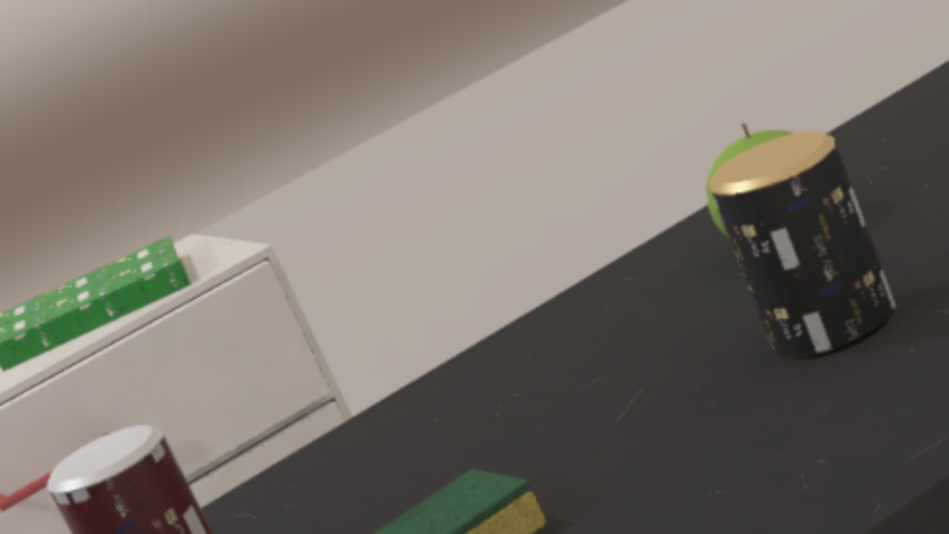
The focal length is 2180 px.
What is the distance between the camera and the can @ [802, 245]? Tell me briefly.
Seen from the camera, the can @ [802, 245] lies at a depth of 46.8 inches.
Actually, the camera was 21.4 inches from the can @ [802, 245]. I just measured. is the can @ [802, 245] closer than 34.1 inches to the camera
Yes
